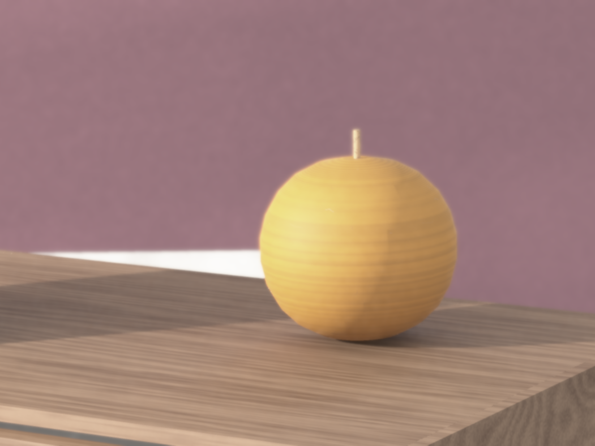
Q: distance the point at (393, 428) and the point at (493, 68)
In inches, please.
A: The distance is about 157.2 inches.
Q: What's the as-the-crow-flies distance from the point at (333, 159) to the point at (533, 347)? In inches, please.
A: Roughly 3.8 inches in a straight line.
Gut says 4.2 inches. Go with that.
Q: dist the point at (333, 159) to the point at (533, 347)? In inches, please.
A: Just about 3.8 inches.
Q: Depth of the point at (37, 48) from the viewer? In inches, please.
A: I'd say 174.7 inches.
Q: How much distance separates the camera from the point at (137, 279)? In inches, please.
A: It's roughly 51.2 inches from the lens.
